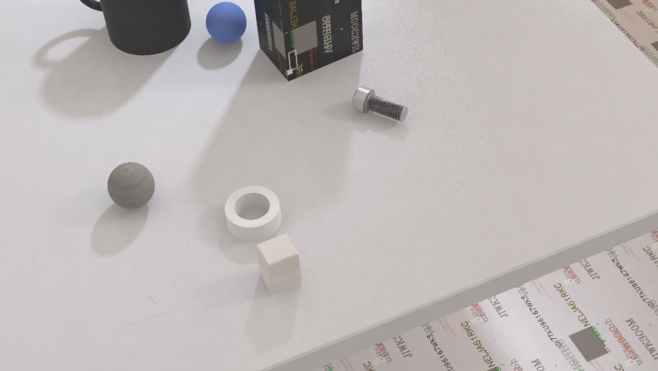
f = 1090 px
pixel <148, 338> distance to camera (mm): 907
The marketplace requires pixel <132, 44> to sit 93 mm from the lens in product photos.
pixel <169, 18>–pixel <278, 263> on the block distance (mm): 346
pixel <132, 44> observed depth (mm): 1136
